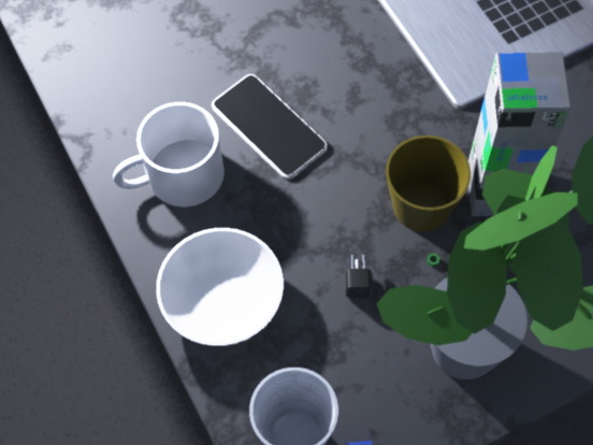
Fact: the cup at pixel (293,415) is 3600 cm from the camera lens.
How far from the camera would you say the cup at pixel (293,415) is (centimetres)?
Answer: 3600 cm can't be right. It looks like about 111.4 cm.
